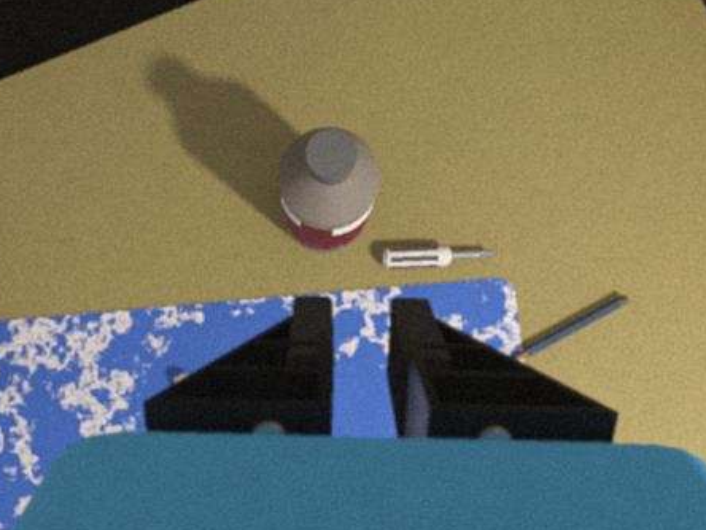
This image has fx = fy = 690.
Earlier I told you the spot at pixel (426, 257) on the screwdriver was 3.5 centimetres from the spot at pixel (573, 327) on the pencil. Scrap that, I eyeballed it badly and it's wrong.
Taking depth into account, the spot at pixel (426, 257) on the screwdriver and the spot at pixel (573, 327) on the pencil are 12 centimetres apart.
